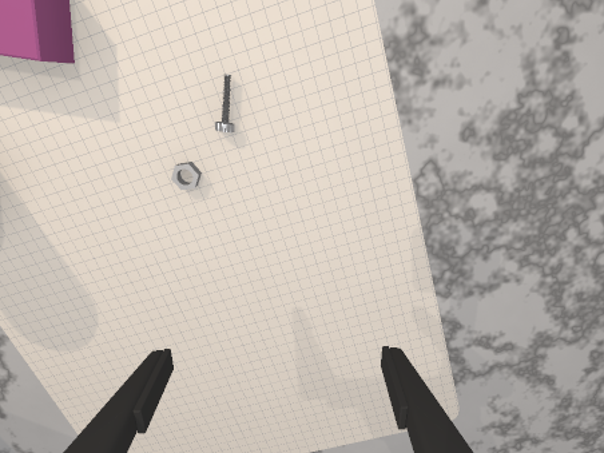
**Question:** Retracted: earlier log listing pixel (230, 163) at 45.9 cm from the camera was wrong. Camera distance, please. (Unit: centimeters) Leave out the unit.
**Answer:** 33.4

